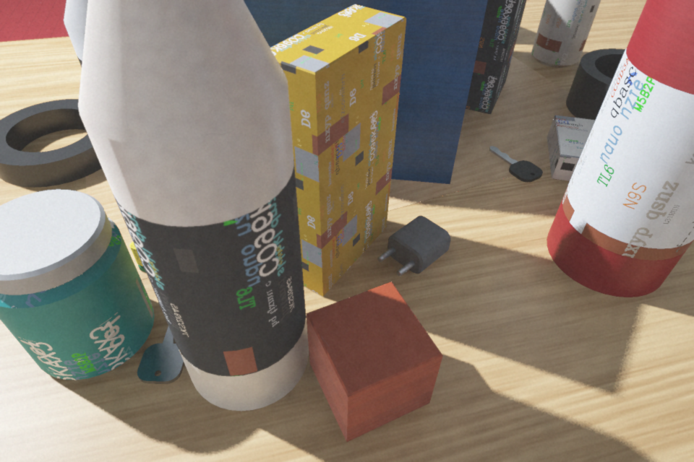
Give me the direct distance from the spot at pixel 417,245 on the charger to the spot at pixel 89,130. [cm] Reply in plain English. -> The Euclidean distance from the spot at pixel 417,245 on the charger to the spot at pixel 89,130 measures 23.8 cm.
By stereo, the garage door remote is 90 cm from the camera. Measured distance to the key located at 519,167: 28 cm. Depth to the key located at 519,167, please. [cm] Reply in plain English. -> The key located at 519,167 sits 28 cm from the camera.
